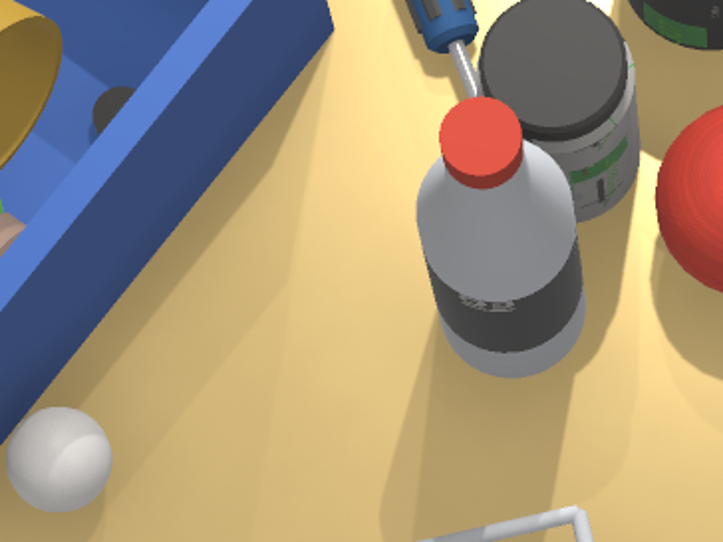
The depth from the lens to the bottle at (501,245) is 1.78 m.
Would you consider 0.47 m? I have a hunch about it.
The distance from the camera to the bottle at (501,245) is 1.78 m.
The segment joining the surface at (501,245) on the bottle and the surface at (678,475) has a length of 0.18 m.
